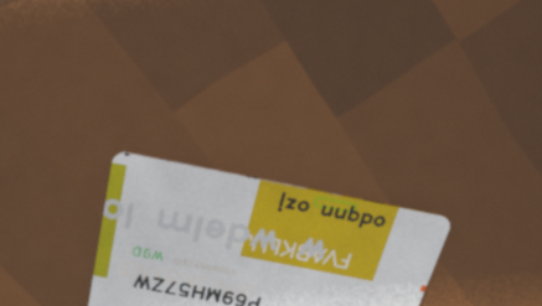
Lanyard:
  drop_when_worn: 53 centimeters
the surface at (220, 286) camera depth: 16.8 centimeters.
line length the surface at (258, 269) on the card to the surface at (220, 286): 1.1 centimeters.
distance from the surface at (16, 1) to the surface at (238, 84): 5.3 centimeters.
